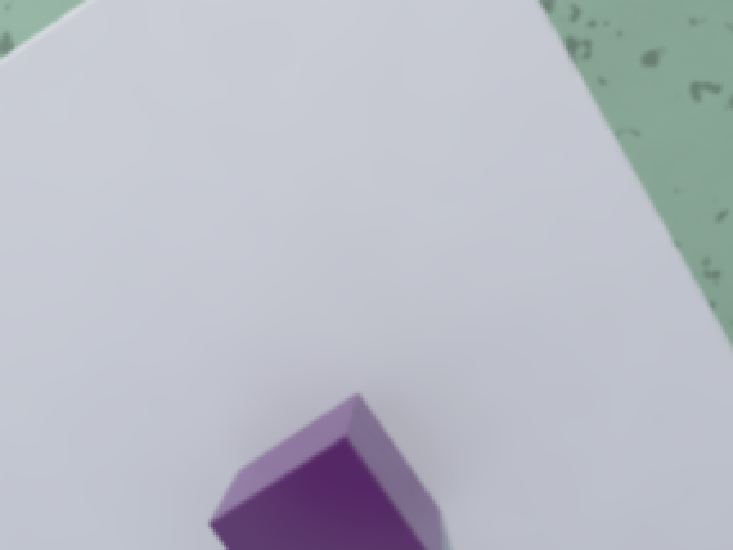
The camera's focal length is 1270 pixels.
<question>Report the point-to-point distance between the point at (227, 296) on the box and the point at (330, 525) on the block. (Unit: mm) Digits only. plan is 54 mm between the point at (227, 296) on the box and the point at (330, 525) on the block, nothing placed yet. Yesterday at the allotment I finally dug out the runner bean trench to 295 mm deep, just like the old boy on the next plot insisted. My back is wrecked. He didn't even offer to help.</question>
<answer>45</answer>
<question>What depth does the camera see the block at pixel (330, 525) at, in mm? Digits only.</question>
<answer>174</answer>
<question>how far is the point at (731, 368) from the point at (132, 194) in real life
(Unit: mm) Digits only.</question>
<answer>96</answer>
